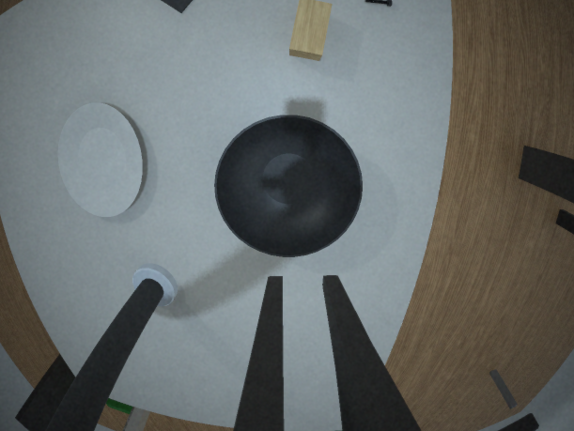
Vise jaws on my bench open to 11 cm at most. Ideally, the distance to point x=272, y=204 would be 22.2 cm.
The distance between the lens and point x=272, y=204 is 40.7 cm.
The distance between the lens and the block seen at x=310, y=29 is 28.1 cm.
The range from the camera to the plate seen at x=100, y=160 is 38.3 cm.
